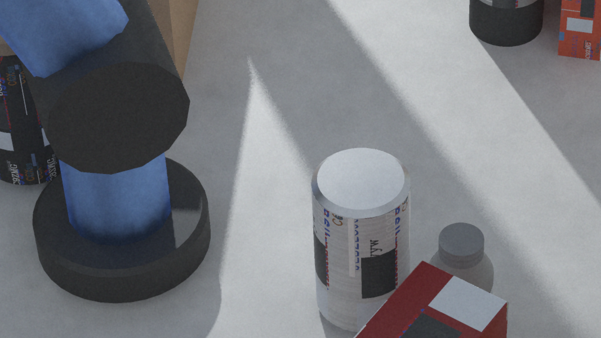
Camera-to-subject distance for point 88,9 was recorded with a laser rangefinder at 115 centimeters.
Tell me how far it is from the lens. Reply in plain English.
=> Along the camera's viewing axis, point 88,9 is 115 centimeters out.
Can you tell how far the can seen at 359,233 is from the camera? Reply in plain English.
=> The distance between the lens and the can seen at 359,233 is 119 centimeters.
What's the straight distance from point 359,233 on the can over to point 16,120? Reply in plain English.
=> A straight line from point 359,233 on the can to point 16,120 would be 27 centimeters long.
